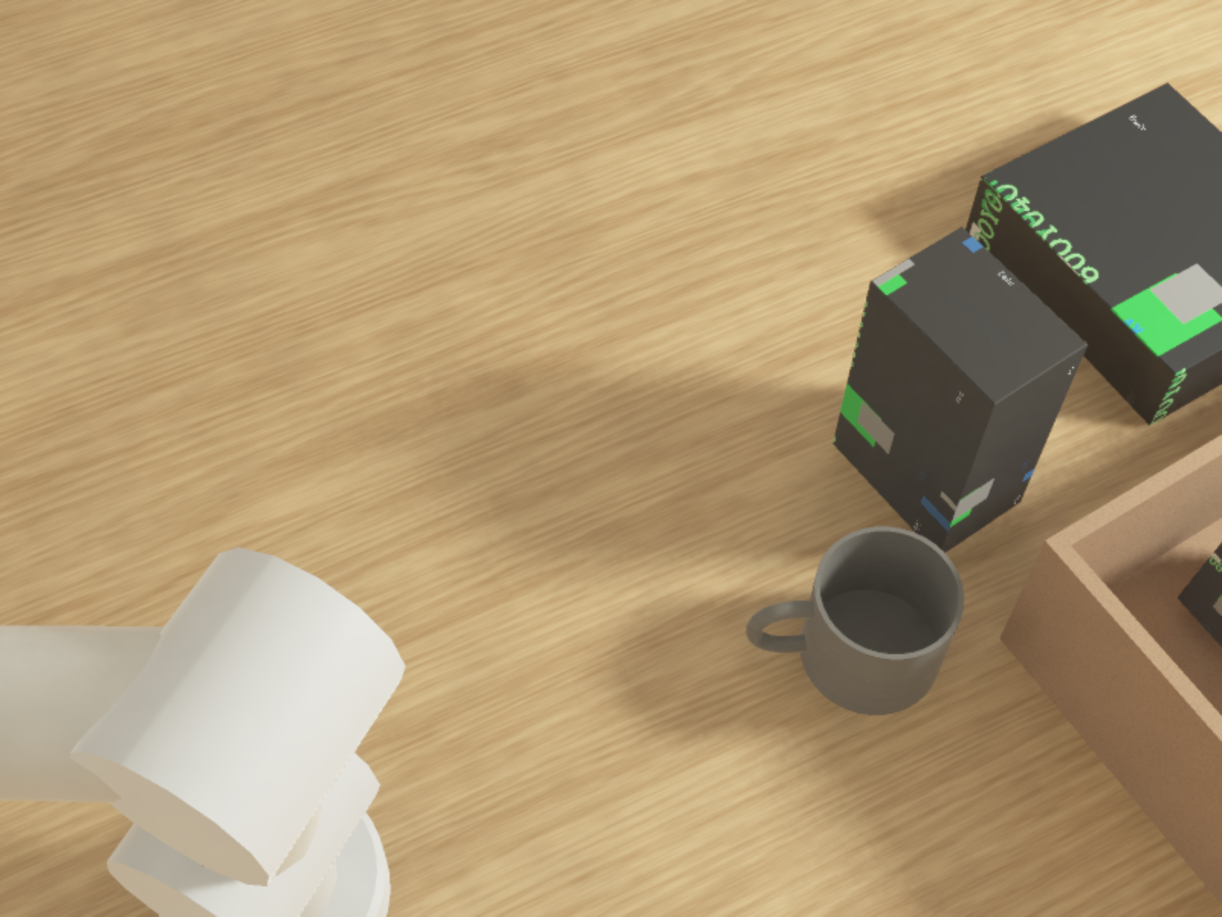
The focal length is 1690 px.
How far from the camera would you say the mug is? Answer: It's about 102.6 centimetres away.
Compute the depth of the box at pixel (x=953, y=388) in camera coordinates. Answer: The camera is 93.4 centimetres from the box at pixel (x=953, y=388).
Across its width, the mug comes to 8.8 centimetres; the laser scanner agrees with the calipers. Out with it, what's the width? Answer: It's 8.8 centimetres, as stated.
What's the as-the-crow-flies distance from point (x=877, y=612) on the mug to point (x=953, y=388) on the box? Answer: 16.2 centimetres
